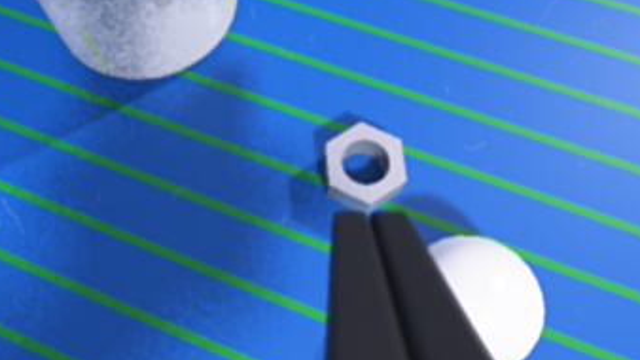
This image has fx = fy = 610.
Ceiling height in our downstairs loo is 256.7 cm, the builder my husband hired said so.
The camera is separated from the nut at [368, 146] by 22.1 cm.
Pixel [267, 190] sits 22.1 cm from the camera.
